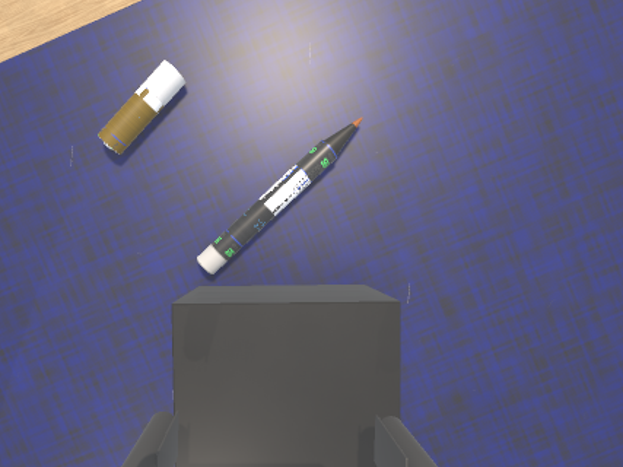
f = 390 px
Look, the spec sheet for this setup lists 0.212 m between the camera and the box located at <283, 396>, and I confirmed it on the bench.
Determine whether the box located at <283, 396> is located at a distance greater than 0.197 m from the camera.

Yes.

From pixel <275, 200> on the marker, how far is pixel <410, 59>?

Around 0.15 m.

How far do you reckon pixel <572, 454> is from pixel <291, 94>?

Around 0.355 m.

